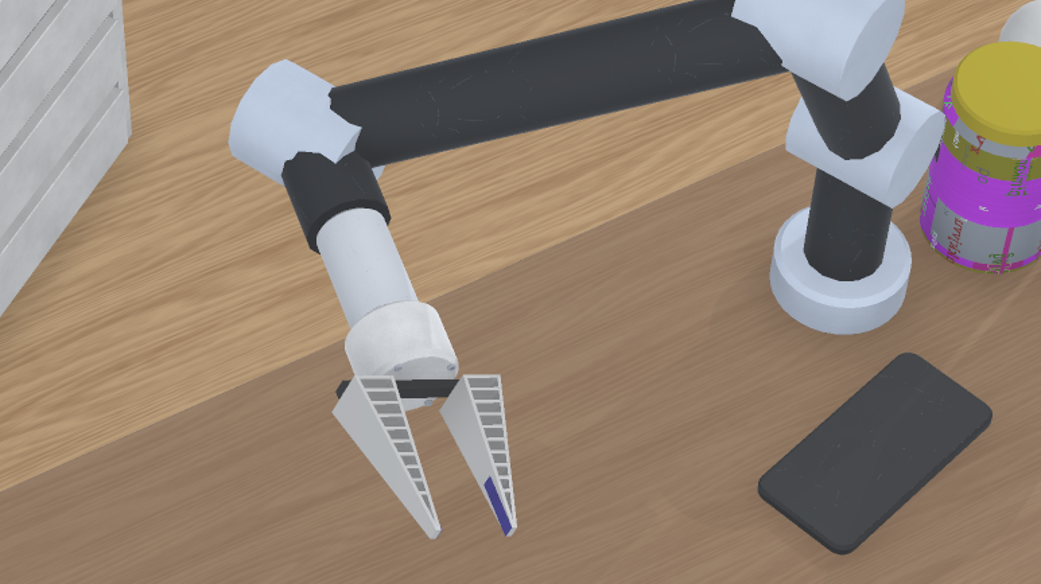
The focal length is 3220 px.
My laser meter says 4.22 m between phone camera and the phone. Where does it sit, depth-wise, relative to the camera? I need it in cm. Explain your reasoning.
Distance from the camera = 422.0 cm (from the question)
There's nothing to calculate: the depth is 422.0 cm.
